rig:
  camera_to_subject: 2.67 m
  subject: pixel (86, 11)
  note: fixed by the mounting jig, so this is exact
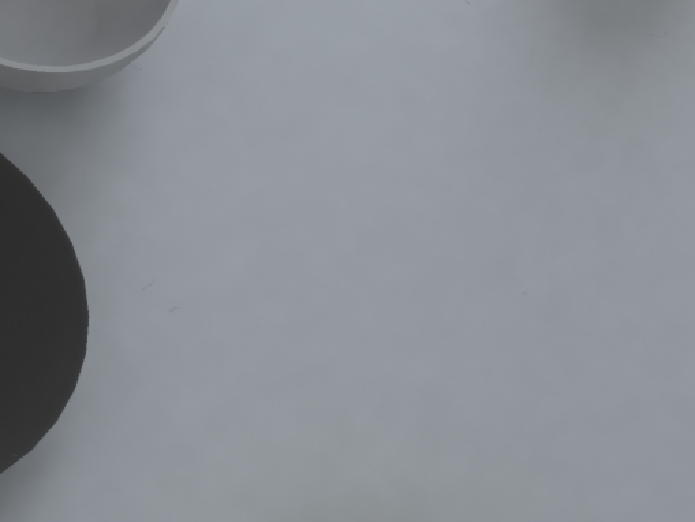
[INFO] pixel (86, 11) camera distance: 2.67 m
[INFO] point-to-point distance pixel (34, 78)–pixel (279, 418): 0.19 m
